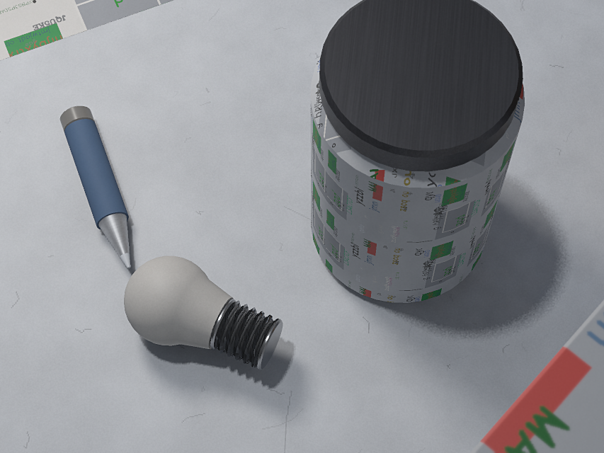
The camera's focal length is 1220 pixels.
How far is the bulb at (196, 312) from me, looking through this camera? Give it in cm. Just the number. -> 55.2
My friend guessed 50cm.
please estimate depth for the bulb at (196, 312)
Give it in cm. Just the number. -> 55.2
